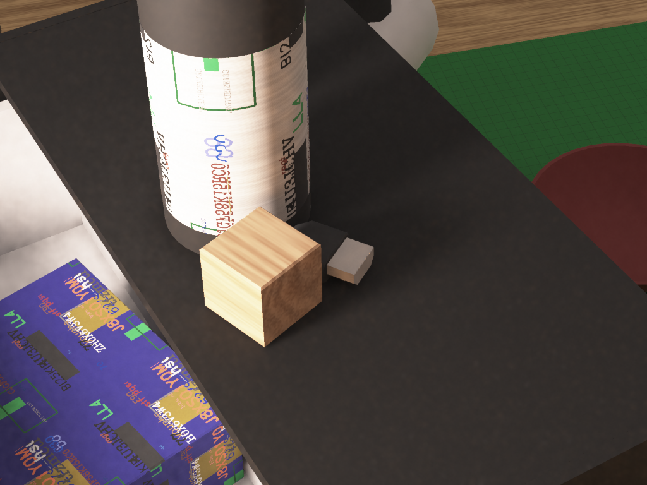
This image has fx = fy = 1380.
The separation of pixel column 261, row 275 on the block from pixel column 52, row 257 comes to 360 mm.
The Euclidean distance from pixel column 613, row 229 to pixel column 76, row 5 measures 2529 mm.
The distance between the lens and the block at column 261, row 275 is 713 mm.
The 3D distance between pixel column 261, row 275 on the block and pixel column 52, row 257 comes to 360 mm.
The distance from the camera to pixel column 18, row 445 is 821 mm.
